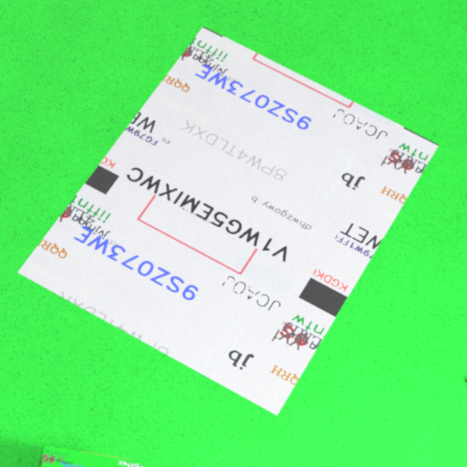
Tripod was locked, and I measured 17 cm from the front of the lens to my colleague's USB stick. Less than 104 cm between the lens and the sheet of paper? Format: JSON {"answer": false}
